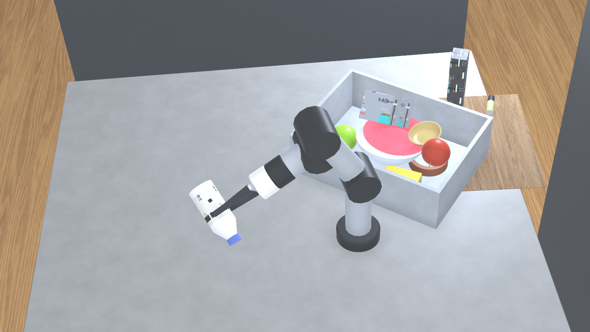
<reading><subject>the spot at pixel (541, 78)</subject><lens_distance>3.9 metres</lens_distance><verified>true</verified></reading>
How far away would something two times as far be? 7.8 metres
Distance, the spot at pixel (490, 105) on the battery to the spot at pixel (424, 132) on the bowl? 0.27 metres
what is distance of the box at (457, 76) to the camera 2.32 metres
